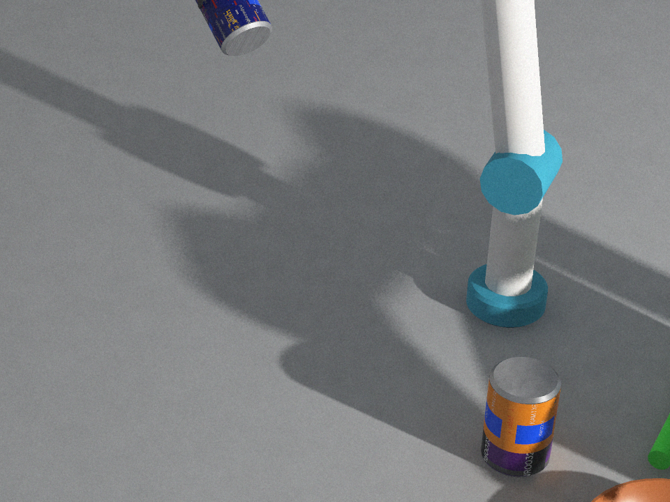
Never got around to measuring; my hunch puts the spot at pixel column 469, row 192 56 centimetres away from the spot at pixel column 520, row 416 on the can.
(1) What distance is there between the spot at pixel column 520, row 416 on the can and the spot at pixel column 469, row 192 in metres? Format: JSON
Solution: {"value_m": 0.57}
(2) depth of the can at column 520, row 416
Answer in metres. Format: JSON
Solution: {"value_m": 1.4}
